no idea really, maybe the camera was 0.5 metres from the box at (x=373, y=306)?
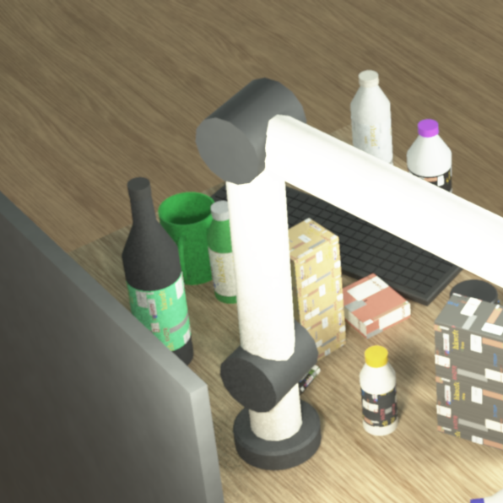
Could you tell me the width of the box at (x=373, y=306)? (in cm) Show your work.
Distance ≈ 248.4 cm
Endpoints: (344, 319), (396, 292)
Size in pixels = √((396 - 344)² + (319 - 292)²) = 59 px
Focal length ≈ 1720 px
Real size = distance × size in pixels / focal length = 248.4 × 59 / 1720 = 8.5 cm
